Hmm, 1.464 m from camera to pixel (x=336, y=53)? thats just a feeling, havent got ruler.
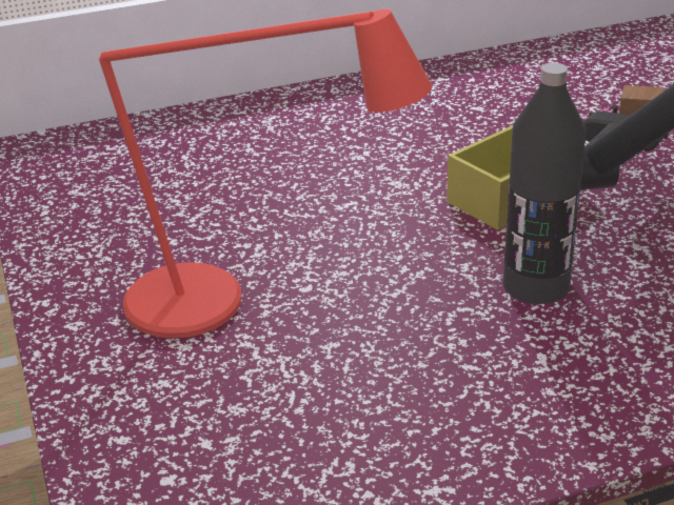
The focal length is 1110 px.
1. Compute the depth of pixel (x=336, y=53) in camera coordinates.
1.992 m
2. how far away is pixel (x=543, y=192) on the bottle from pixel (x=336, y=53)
0.762 m
